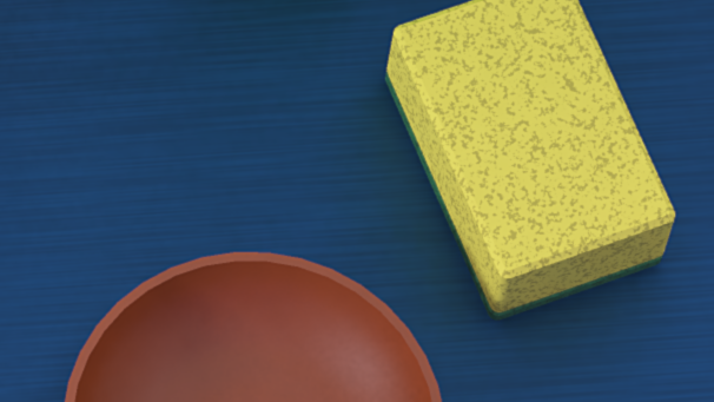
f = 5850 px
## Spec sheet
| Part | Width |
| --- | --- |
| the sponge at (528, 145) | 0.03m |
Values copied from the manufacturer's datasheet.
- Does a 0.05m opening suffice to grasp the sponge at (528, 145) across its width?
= Yes
